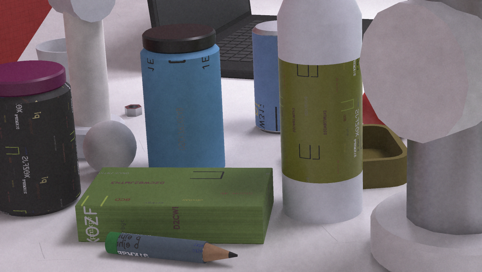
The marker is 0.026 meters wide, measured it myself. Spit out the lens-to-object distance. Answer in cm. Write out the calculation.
True size = 2.6 cm (your figure)
Opposite edges: (170, 259), (172, 238)
Size in the image = √((172 − 170)² + (259 − 238)²) = 21 px
Focal length ≈ 1010 px
Distance = focal length × true size ÷ size in the image = 1010 × 2.6 ÷ 21 = 125.0 cm
